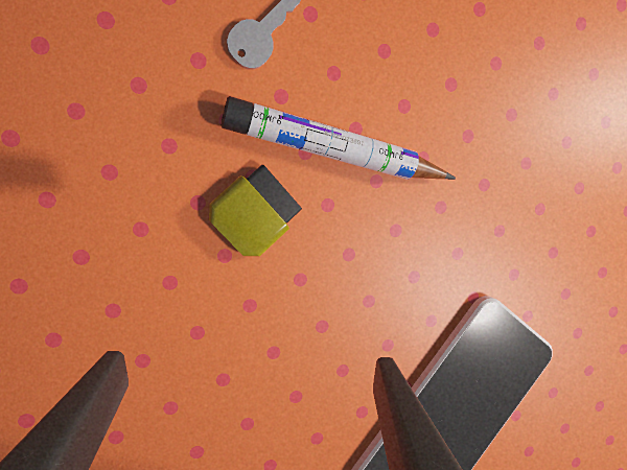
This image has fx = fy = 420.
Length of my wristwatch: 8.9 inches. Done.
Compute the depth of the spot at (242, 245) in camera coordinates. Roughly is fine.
9 inches.
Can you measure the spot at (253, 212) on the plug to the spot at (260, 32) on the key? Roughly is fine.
4 inches.
